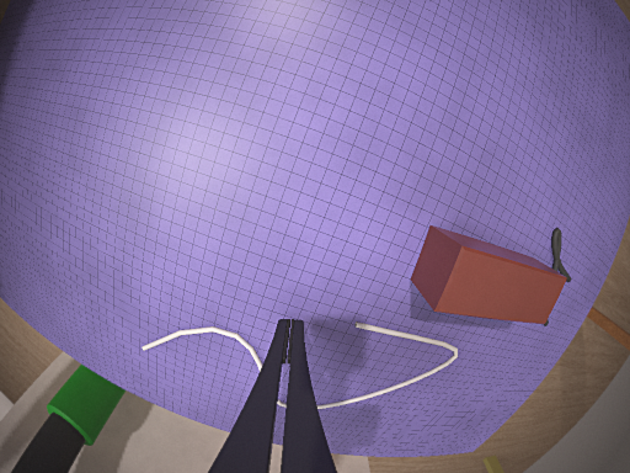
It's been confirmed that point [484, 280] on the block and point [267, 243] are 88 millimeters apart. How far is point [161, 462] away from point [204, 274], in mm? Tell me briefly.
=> 347 millimeters
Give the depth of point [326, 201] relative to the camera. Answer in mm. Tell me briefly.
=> Depth: 108 millimeters.
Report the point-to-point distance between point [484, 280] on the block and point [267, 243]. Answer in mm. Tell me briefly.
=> Based on your figure, 88 millimeters.
